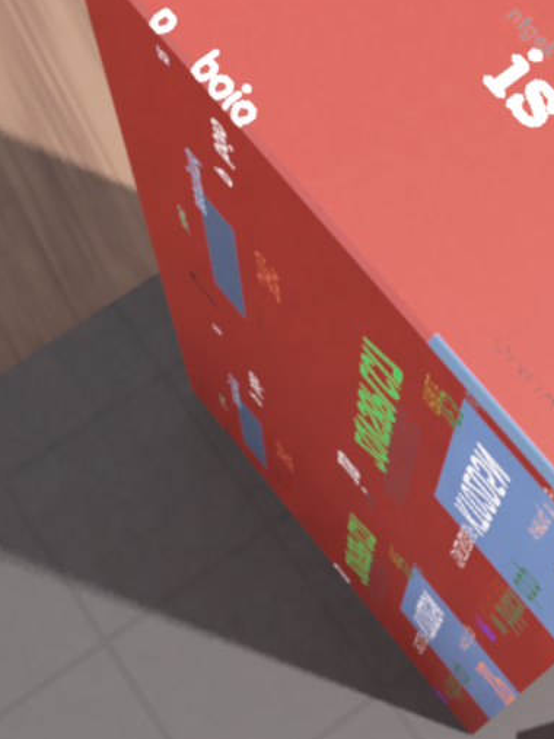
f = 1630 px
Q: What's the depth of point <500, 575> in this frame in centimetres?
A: 20.5 cm
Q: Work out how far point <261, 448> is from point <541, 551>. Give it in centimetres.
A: 14.5 cm
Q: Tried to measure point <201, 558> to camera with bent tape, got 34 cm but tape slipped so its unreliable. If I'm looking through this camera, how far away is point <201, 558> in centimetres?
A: 34.5 cm
